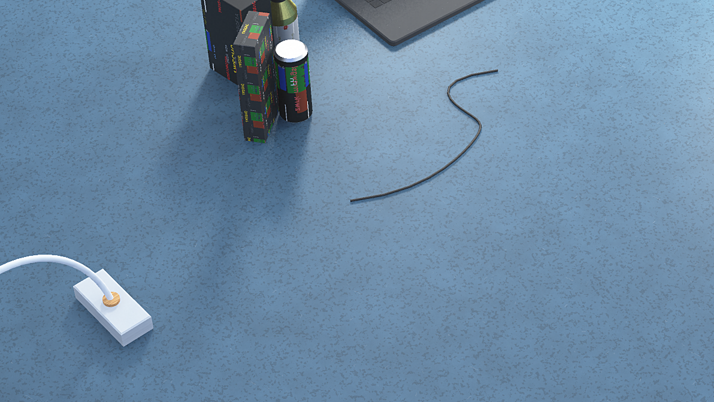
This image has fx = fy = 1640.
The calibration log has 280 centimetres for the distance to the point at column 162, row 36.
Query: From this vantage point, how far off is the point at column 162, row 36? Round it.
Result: According to the information above, 280 centimetres.
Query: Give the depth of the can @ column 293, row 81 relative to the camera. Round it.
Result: 256 centimetres.
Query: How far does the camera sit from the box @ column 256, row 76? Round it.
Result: It's 250 centimetres away.
